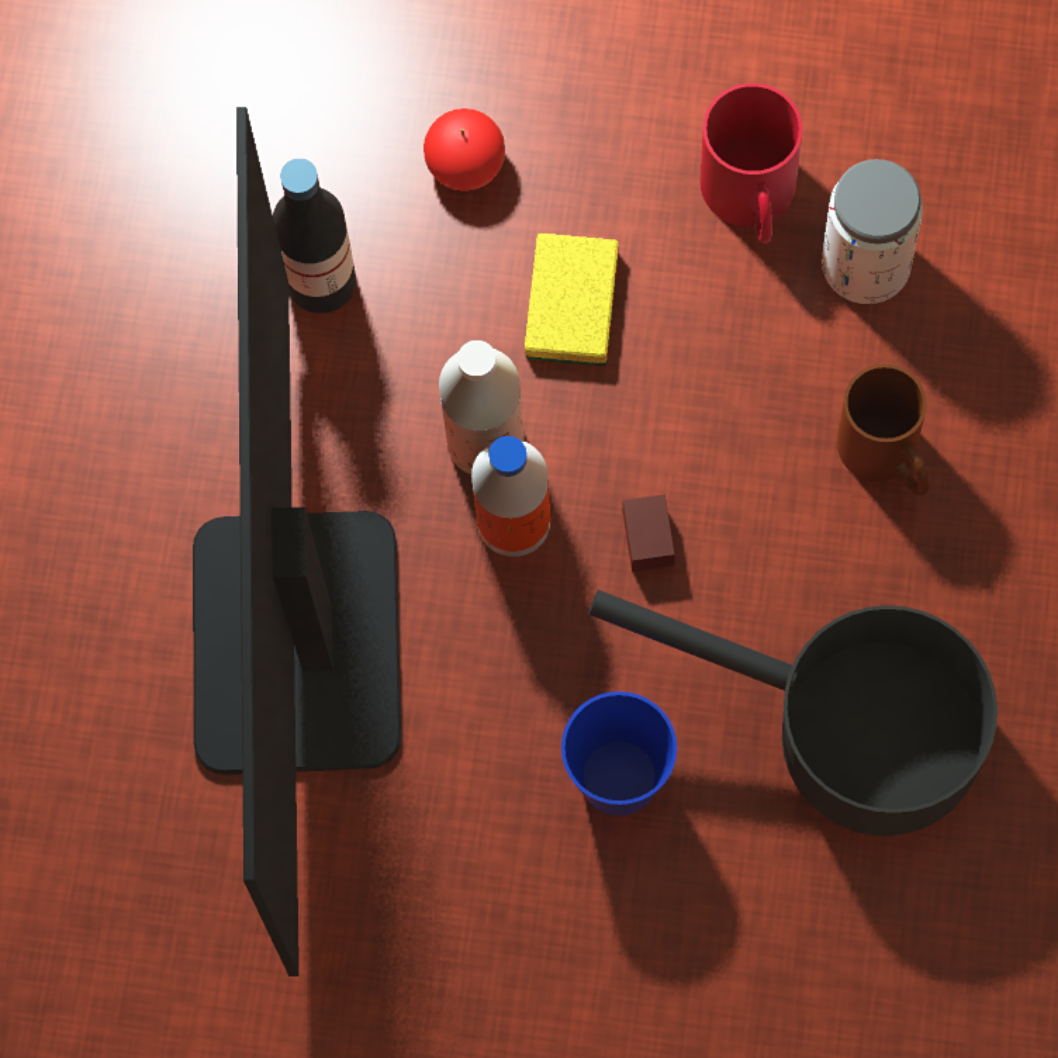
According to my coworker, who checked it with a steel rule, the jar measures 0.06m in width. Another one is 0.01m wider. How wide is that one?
0.07m.
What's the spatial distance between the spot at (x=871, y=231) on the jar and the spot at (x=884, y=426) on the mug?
About 0.15m.
